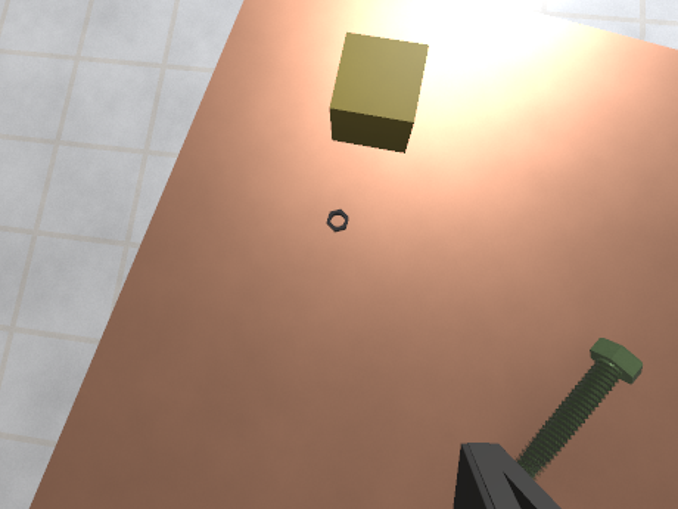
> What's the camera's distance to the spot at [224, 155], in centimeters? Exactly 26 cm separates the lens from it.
You said it's 26 cm.
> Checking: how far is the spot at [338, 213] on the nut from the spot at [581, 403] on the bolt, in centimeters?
It comes to 13.4 cm.
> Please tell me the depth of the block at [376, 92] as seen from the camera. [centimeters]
It's 22.4 cm away.
